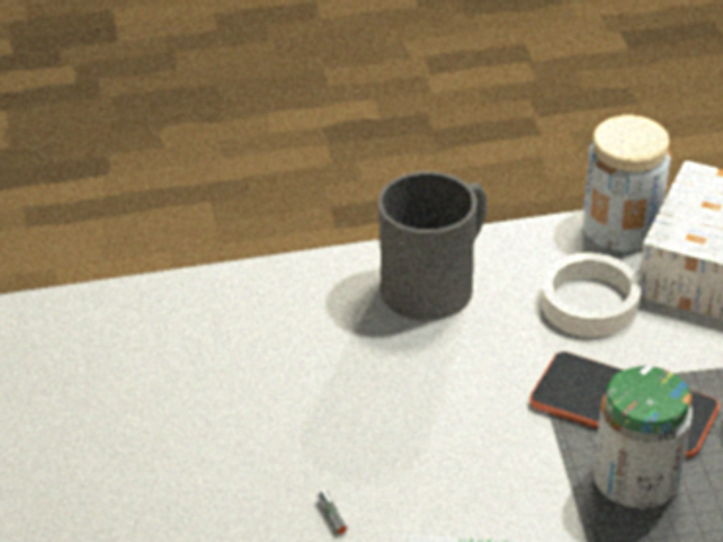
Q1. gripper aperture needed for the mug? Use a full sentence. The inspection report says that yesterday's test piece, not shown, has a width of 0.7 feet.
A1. The width of the mug is 0.3 feet.

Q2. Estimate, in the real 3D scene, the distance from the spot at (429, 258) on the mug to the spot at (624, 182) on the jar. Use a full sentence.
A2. The direct distance between the spot at (429, 258) on the mug and the spot at (624, 182) on the jar works out to 0.7 feet.

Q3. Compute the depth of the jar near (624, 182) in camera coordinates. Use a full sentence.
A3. The jar near (624, 182) has a depth from the camera of 5.4 feet.

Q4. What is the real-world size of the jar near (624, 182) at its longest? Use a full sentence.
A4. The longest visible dimension of the jar near (624, 182) is 0.4 feet.

